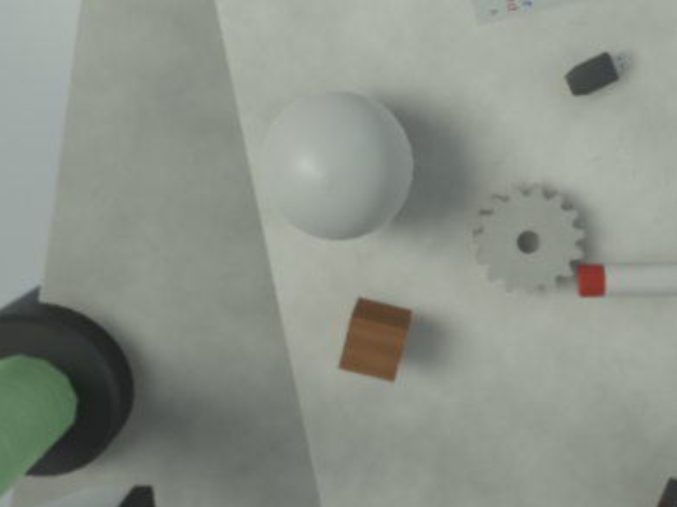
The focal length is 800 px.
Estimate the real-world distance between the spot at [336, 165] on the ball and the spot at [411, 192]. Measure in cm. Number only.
7.5
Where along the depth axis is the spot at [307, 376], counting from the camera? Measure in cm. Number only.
43
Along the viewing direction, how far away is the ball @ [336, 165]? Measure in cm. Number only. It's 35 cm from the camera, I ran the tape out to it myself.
35
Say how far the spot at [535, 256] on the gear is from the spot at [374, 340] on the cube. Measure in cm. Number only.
9.4
